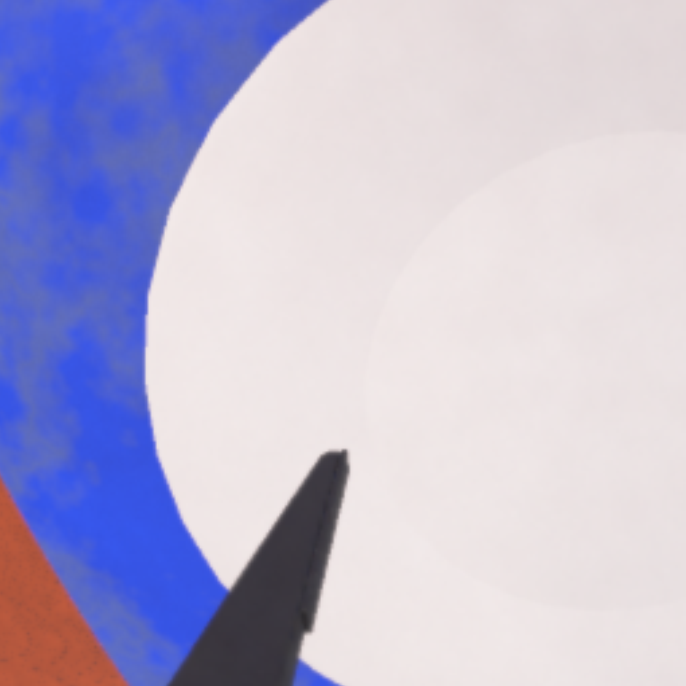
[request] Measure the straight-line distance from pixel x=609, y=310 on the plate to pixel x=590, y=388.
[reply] About 23 millimetres.
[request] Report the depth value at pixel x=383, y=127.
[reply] The camera is 169 millimetres from pixel x=383, y=127.
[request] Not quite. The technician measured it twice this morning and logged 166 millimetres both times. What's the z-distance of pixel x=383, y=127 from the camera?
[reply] The stated value is 166 millimetres.
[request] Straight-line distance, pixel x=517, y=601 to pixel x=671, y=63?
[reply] Straight line: 162 millimetres.
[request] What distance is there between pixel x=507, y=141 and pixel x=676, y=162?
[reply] 40 millimetres
